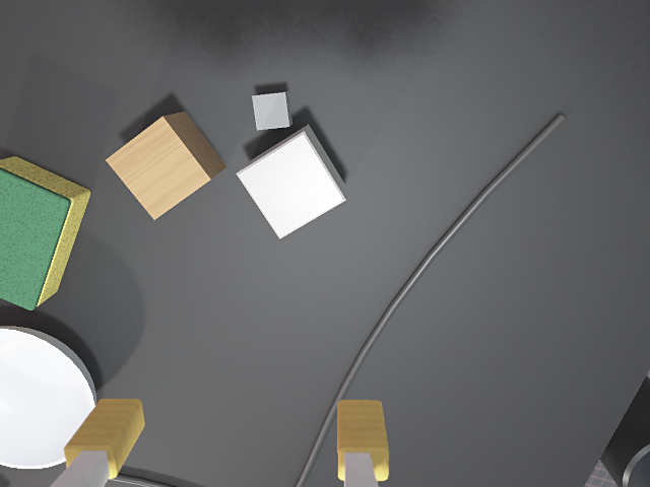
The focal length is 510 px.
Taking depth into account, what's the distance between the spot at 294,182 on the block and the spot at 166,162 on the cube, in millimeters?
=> 86 millimeters.
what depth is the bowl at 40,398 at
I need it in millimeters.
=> 452 millimeters.
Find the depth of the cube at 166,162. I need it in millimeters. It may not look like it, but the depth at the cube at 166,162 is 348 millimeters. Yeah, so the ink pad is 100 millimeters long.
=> 348 millimeters.
